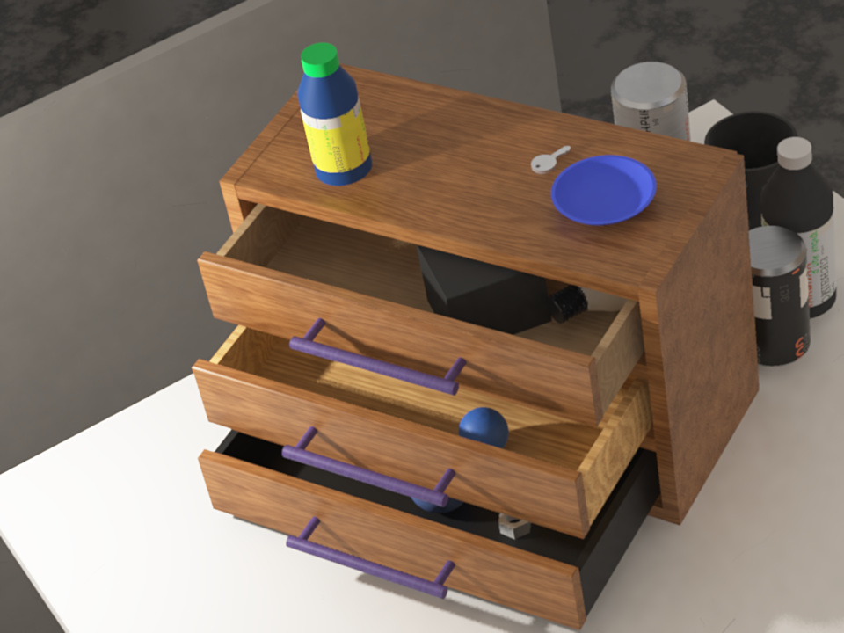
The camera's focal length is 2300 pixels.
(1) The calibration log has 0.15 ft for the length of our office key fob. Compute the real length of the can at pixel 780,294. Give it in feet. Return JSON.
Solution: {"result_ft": 0.4}
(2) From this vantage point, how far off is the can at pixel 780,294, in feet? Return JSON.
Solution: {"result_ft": 6.7}
